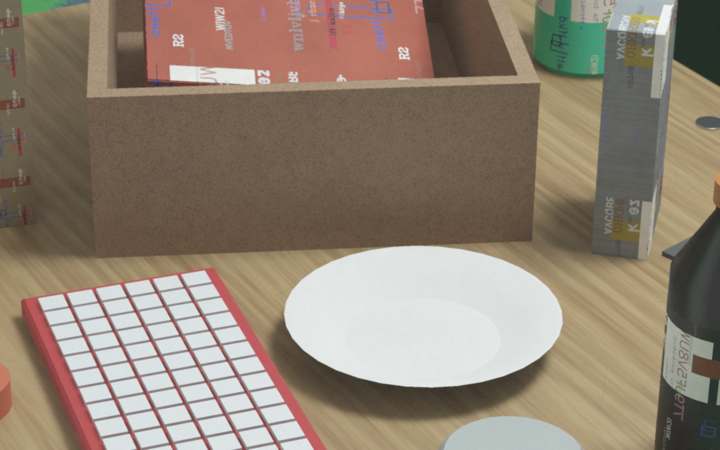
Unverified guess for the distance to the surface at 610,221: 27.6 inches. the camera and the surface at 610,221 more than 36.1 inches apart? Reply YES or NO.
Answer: YES
